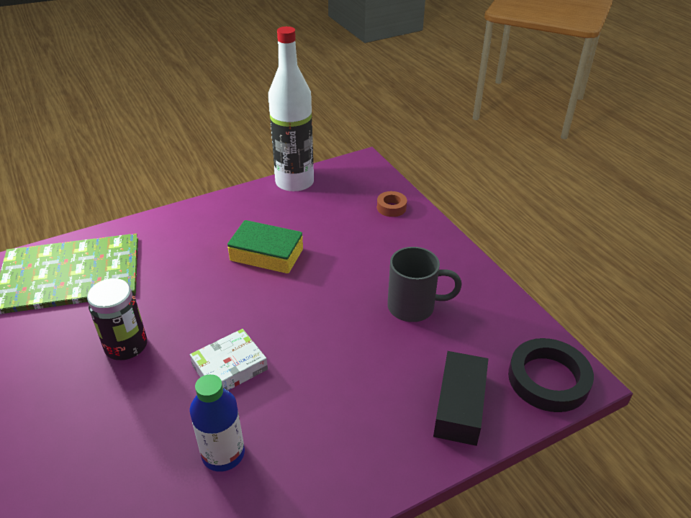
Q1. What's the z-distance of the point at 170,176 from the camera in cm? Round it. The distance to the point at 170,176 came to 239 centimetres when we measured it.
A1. 239 centimetres

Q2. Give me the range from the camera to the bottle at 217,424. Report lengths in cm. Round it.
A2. 71 centimetres

